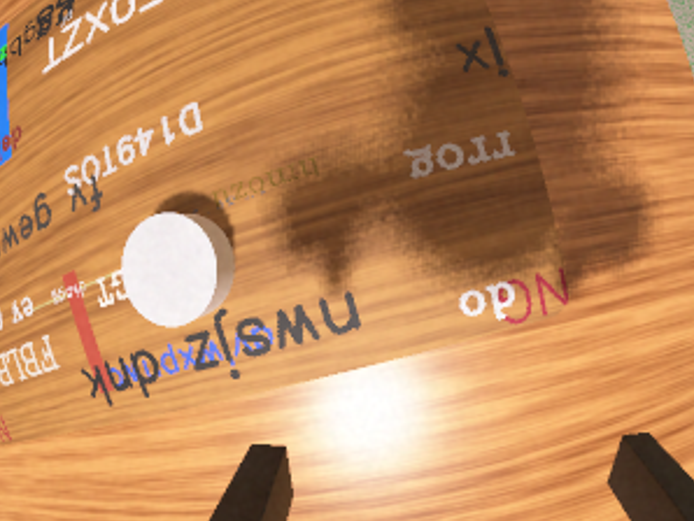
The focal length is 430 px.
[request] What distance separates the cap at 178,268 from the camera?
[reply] 153 mm
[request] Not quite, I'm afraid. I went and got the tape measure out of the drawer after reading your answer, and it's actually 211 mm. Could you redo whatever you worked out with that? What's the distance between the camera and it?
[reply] 211 mm
